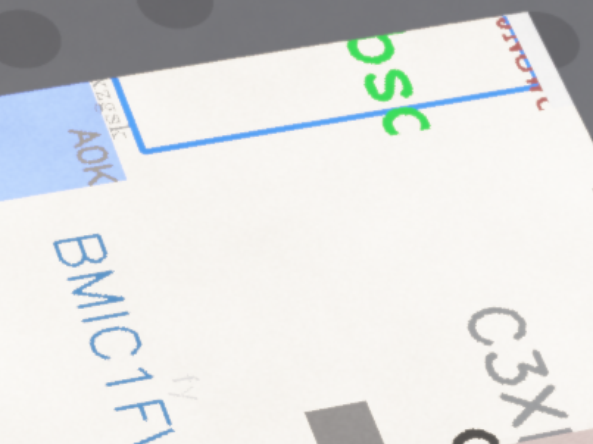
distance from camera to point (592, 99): 0.599 m.
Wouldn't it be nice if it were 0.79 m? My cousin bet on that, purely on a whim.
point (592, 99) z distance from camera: 0.599 m.
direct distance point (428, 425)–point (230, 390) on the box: 0.029 m.
